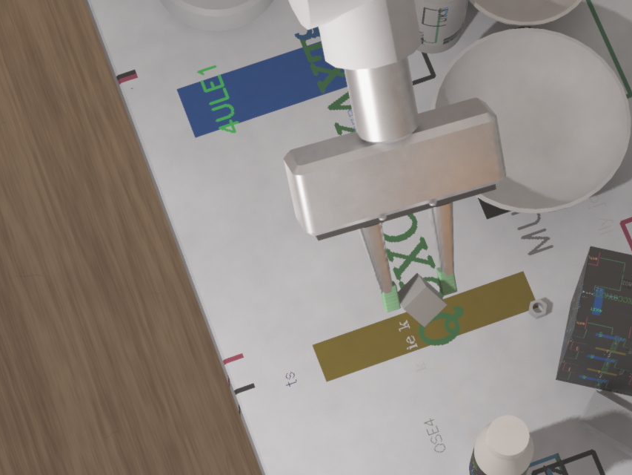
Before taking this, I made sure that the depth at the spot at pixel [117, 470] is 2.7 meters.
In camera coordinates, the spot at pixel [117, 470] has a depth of 2.7 meters.
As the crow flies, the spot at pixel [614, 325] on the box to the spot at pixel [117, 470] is 0.9 meters.
